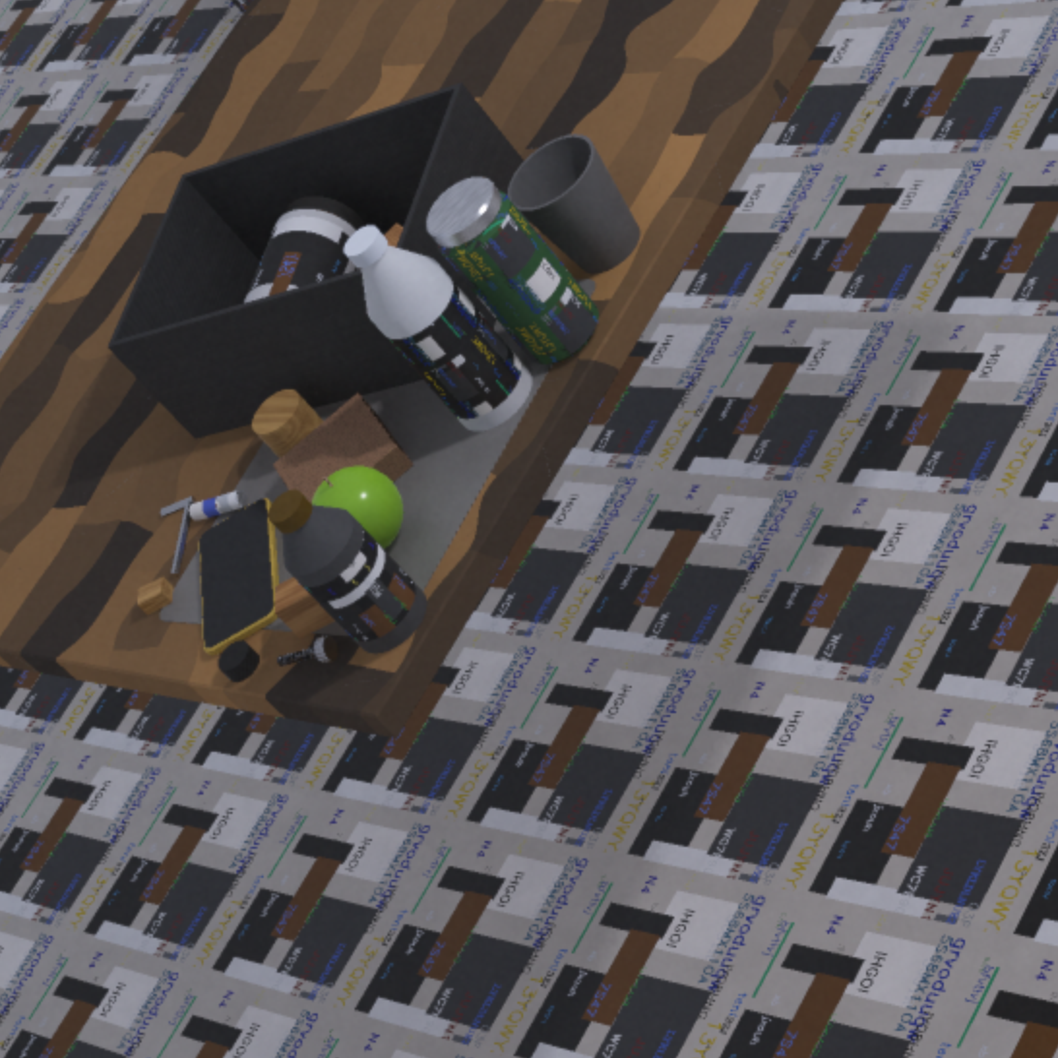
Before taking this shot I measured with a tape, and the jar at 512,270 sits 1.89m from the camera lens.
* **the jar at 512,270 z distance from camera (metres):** 1.89
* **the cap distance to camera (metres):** 1.92
